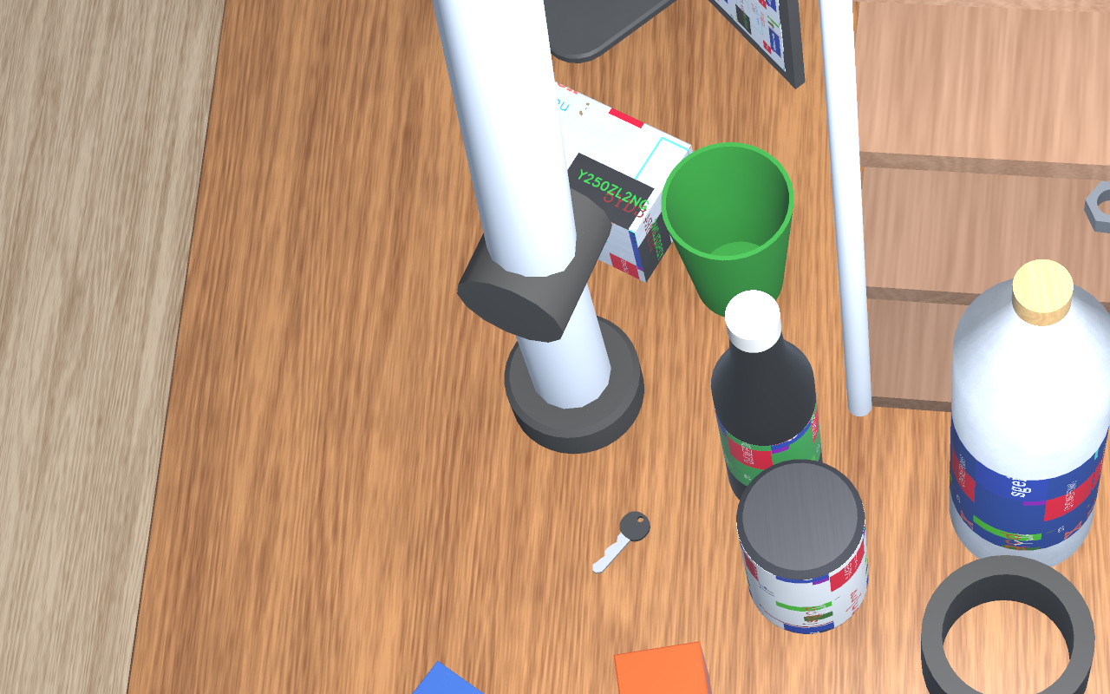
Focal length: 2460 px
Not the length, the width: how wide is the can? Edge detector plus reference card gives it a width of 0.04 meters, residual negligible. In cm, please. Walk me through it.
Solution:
True size = 4.0 cm (as stated)
There's nothing to calculate: the width is 4.0 cm.
